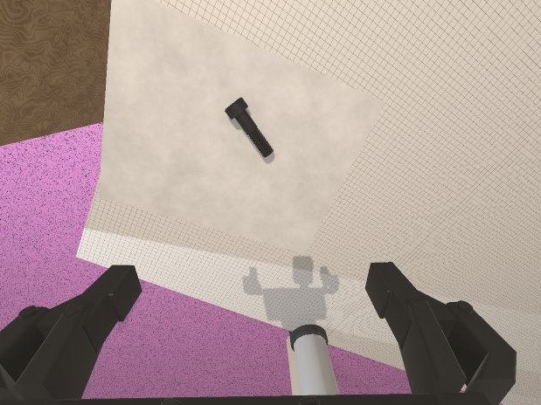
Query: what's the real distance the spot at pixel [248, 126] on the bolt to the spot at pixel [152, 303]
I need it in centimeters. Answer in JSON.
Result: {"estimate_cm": 188.4}
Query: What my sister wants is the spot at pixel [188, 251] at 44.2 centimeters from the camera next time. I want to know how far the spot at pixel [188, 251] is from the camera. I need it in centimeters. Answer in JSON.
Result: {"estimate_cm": 46}
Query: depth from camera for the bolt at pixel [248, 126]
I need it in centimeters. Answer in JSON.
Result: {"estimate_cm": 33.8}
